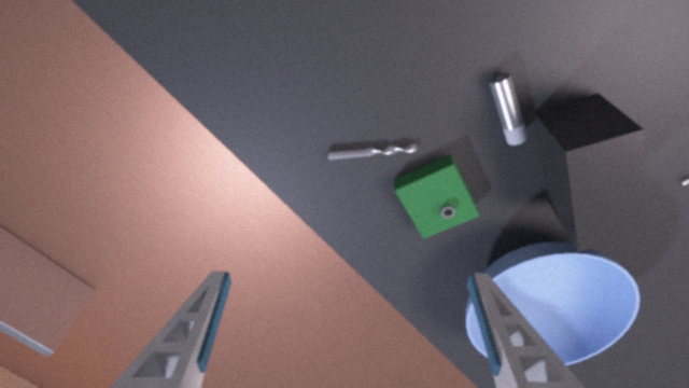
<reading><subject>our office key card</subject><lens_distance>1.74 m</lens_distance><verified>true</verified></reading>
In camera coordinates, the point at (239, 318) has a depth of 1.773 m.
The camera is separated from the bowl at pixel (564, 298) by 0.536 m.
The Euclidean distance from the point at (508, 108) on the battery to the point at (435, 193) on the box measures 0.104 m.
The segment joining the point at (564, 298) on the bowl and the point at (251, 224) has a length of 1.139 m.
